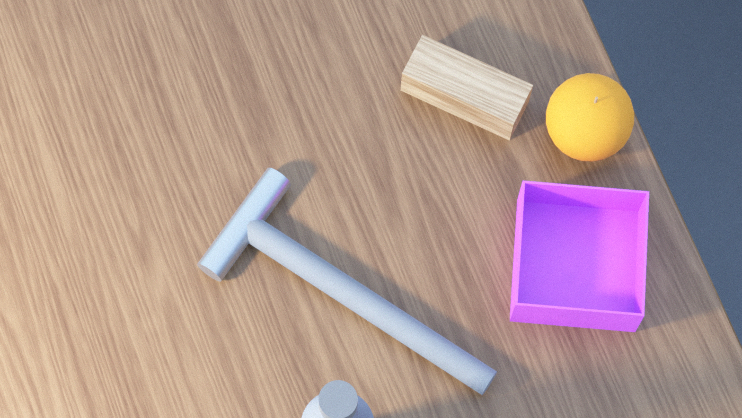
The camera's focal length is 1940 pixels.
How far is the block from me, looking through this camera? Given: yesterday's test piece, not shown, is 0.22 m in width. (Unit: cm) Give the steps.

Actual span ≈ 5.6 cm
Endpoints: (453, 114), (478, 60)
Span in pixels = sqrt((478 - 453)^2 + (114 - 60)^2) = 60 px
Depth = focal length * actual span / span in pixels = 1940 * 5.6 / 60 = 181.1 cm
